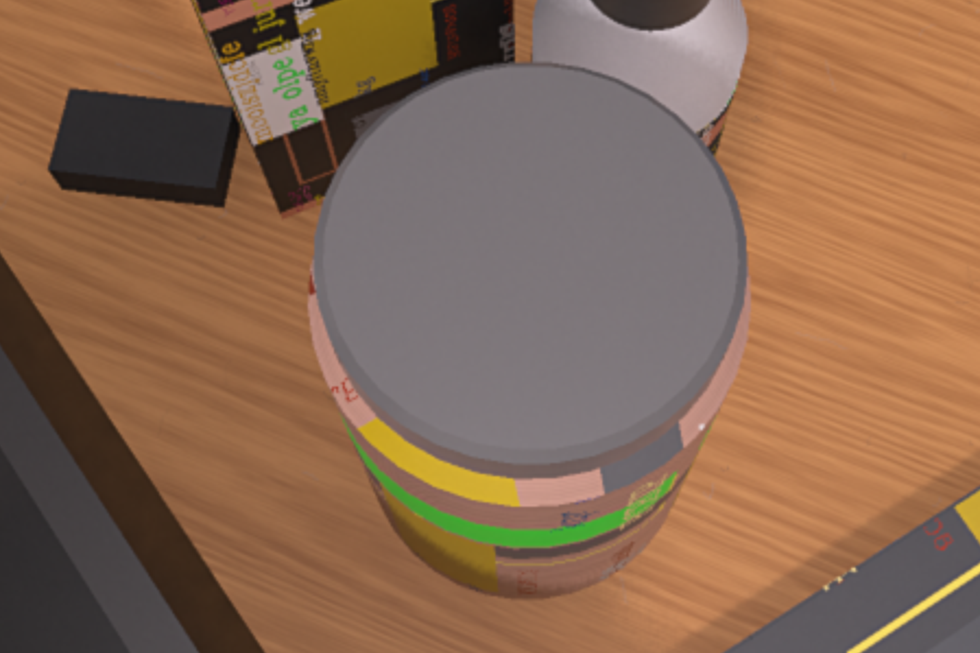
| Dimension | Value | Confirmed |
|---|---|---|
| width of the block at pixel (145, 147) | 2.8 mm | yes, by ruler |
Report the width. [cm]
It looks closer to 2.8 cm, so I'd double-check that 2.8 mm.
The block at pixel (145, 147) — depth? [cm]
approximately 38.5 cm
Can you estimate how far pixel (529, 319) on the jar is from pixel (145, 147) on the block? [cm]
approximately 18.8 cm
